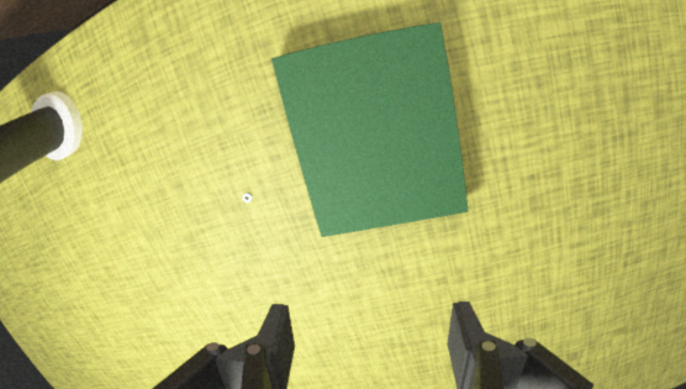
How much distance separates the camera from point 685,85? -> 34.4 cm
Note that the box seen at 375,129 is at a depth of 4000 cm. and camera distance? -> About 37.6 cm, going by the photo. Is 4000 cm a typo?
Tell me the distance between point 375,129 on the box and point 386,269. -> 18.9 cm
